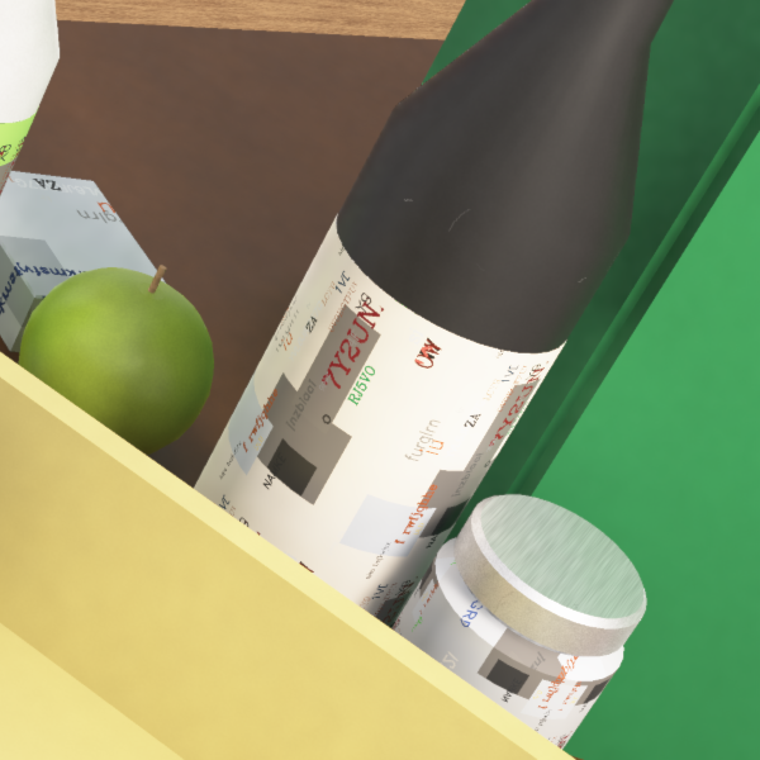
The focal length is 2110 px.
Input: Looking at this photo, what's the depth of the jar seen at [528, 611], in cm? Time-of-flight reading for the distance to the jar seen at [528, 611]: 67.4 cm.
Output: 67.4
